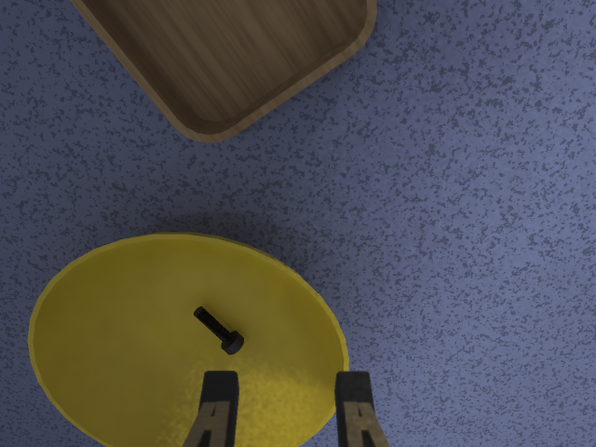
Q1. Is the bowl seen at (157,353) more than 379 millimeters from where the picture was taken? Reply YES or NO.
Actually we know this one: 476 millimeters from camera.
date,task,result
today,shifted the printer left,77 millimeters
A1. YES

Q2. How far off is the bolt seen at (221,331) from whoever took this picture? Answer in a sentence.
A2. The depth is 447 millimeters.

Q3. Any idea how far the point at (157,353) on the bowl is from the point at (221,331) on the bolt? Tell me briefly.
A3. 78 millimeters

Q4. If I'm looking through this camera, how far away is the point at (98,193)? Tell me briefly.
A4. Depth: 401 millimeters.

